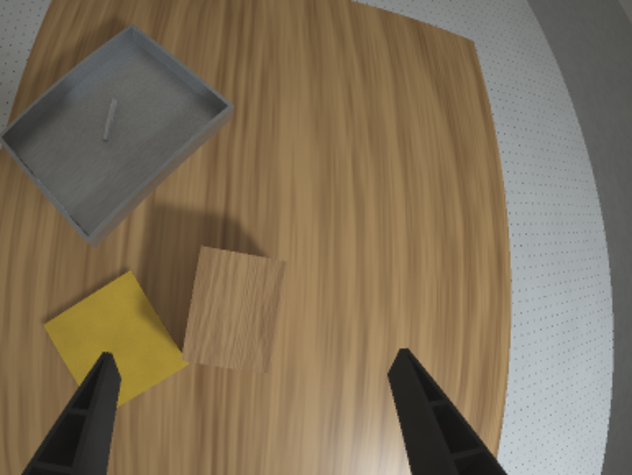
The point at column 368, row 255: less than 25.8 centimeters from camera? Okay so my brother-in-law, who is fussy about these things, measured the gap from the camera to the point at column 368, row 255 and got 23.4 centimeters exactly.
yep

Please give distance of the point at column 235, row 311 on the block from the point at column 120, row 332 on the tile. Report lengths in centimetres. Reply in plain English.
It comes to 6.6 centimeters.

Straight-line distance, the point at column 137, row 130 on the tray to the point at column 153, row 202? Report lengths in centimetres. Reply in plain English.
Straight line: 4.6 centimeters.

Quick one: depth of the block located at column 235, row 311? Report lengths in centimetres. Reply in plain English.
The camera is 17.6 centimeters from the block located at column 235, row 311.

